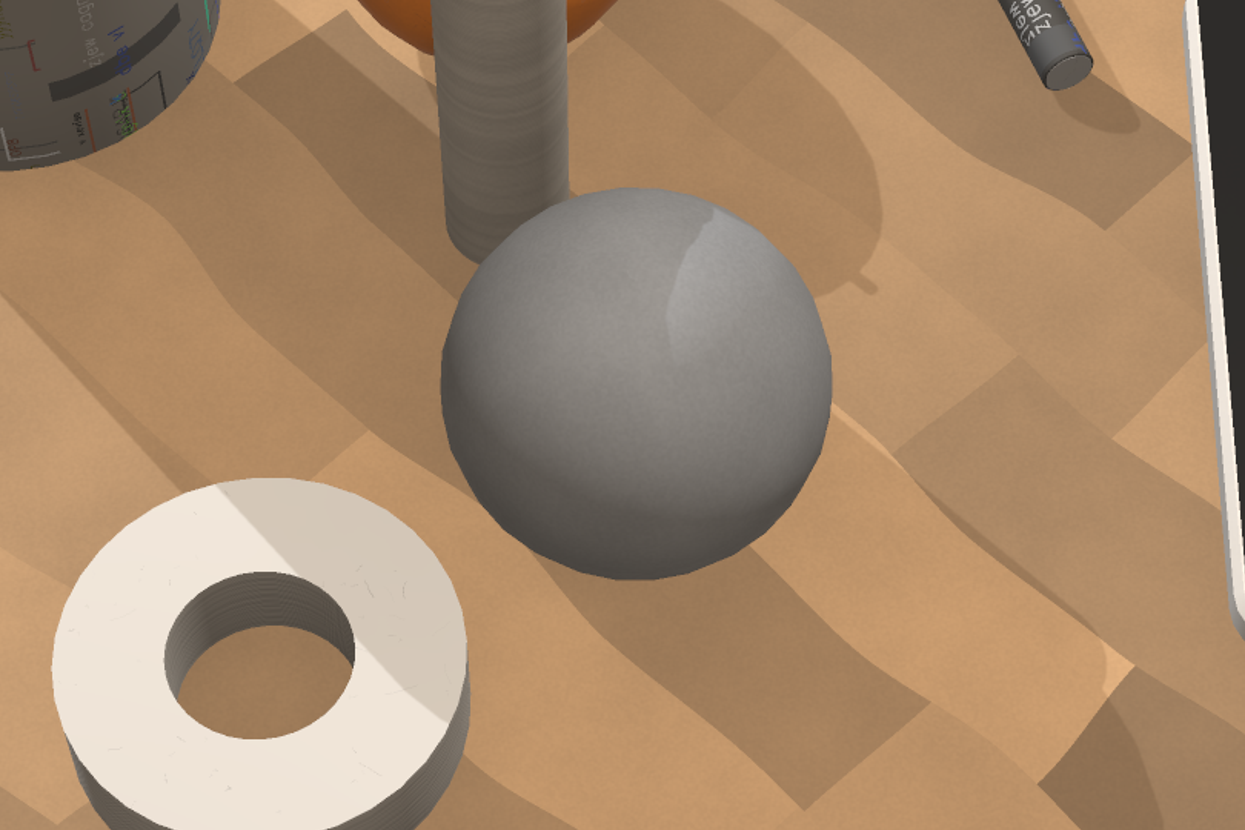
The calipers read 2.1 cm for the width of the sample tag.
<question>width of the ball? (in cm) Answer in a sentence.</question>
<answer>It measures about 6.5 cm.</answer>
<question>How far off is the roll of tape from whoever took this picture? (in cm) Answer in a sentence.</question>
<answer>Its depth is about 54.7 cm.</answer>
